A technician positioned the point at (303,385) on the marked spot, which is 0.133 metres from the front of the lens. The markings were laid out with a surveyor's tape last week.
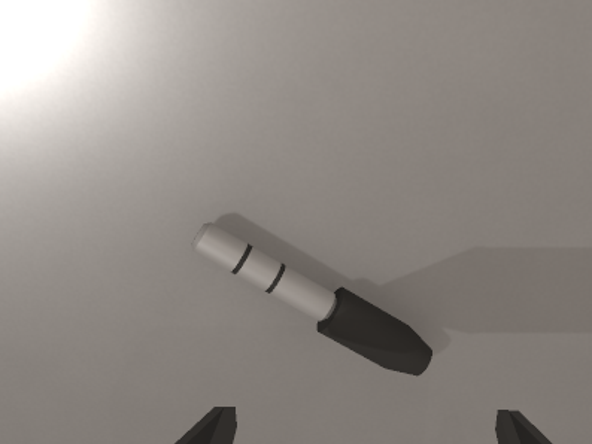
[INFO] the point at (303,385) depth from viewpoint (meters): 0.133
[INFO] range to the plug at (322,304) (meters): 0.114
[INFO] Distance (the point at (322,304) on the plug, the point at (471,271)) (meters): 0.032
